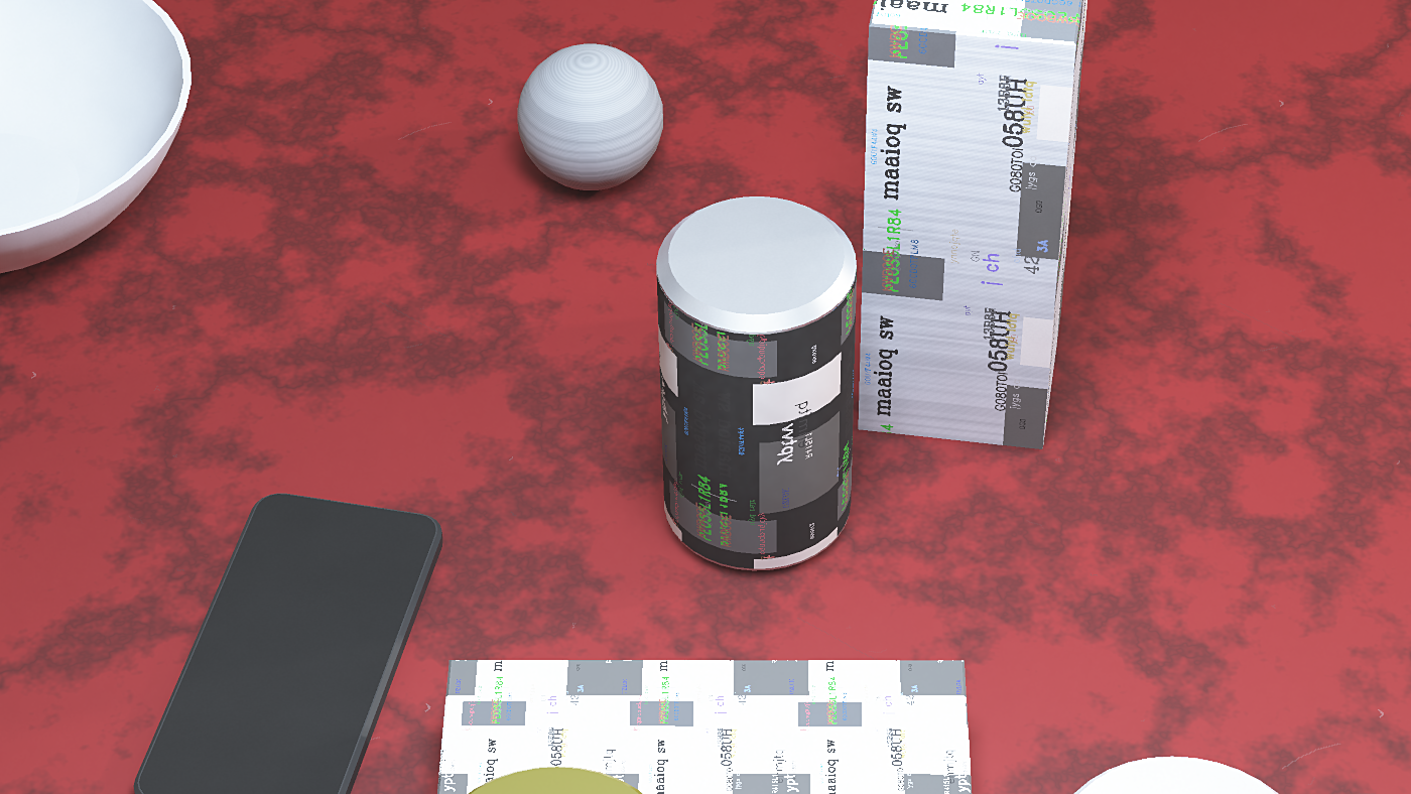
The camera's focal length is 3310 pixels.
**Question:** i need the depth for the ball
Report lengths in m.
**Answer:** 1.257 metres

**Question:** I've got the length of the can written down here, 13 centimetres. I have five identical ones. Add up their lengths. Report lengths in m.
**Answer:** 0.65 metres

